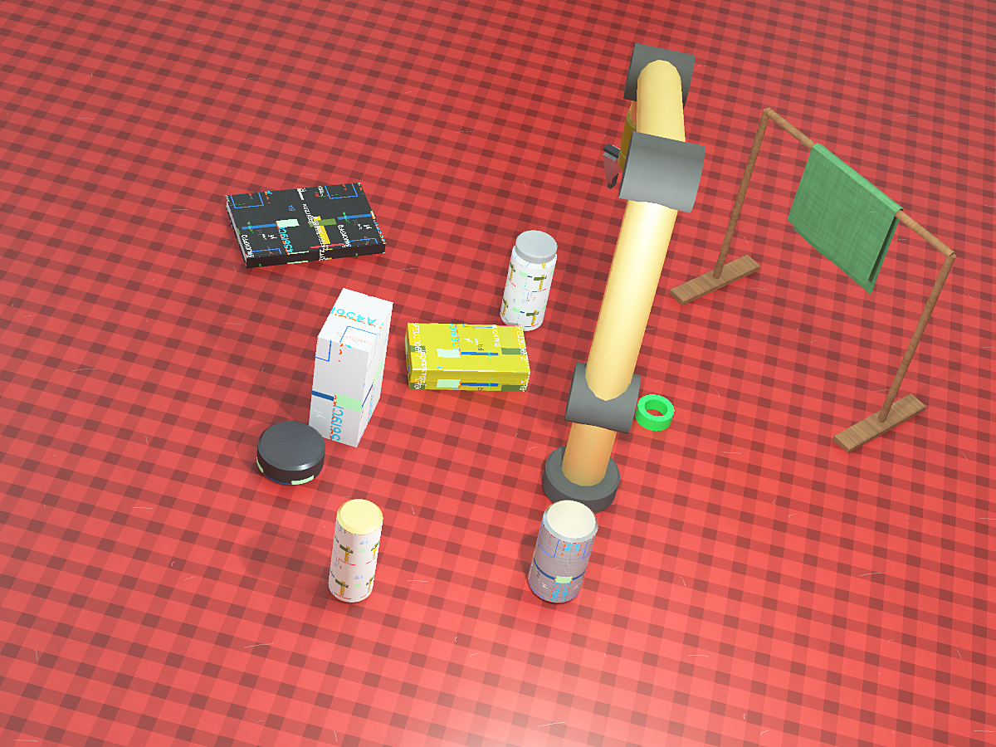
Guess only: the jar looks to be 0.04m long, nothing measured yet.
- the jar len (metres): 0.14
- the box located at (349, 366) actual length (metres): 0.2
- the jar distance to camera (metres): 2.4
